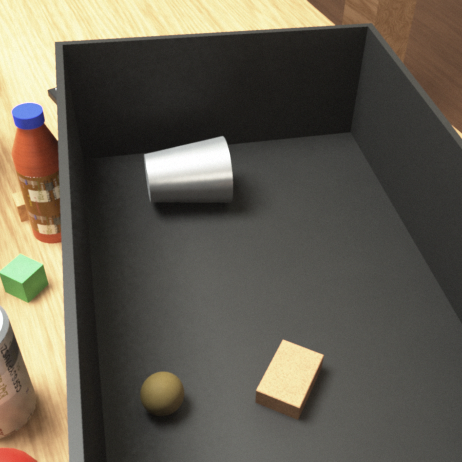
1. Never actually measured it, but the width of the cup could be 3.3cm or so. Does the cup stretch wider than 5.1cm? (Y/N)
Y.
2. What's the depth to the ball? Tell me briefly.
Measured from the camera, the ball is 57.6cm away.
